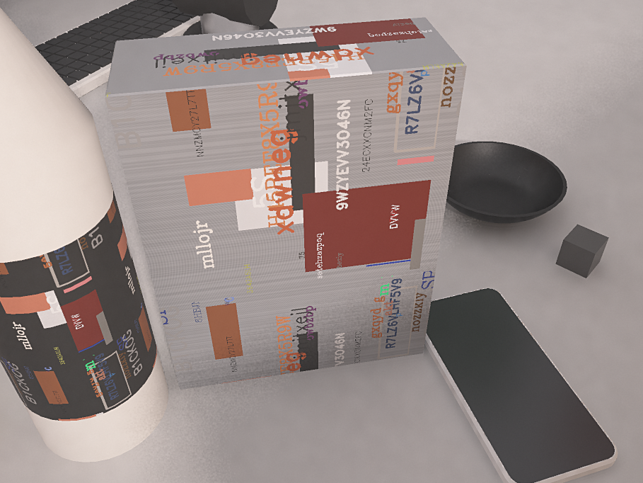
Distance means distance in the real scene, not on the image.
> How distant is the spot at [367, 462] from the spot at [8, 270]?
21.1 cm
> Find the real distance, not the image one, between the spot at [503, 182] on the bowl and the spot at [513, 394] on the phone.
23.1 cm
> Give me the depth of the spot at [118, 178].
55.9 cm
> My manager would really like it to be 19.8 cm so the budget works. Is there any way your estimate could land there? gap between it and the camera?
55.9 cm
